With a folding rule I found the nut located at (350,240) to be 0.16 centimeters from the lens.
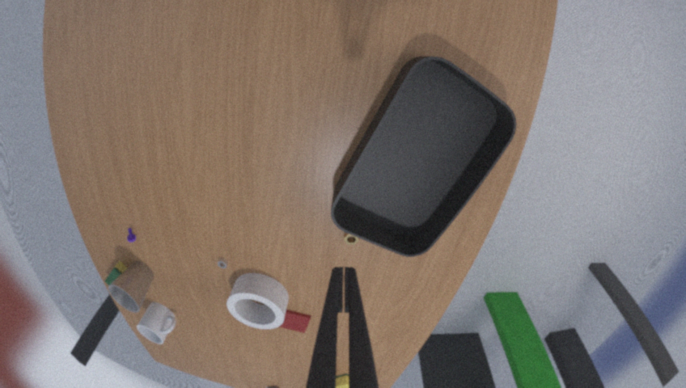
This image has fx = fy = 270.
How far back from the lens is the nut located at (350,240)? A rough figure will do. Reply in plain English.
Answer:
Roughly 40 centimeters. The 0.16 centimeters figure must have the wrong number or unit.
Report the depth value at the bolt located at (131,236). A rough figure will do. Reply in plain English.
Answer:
I'd estimate 42 centimeters.
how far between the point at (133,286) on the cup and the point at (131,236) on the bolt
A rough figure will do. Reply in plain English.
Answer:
approx 10 centimeters
